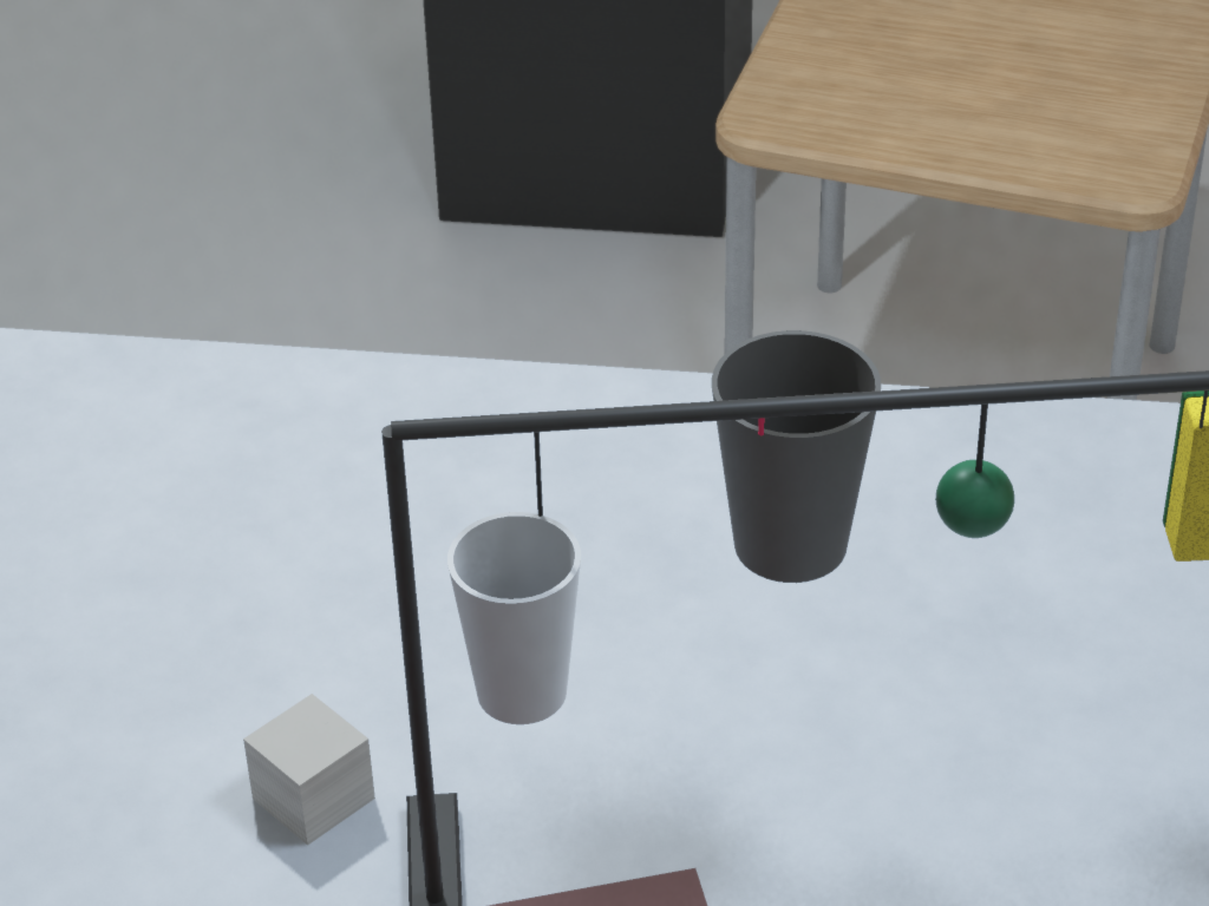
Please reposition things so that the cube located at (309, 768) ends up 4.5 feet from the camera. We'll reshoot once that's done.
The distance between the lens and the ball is 4.5 feet.
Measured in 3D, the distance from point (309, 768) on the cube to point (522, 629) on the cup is 1 foot.
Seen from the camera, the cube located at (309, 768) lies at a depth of 5.2 feet.
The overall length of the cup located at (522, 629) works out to 0.4 feet.
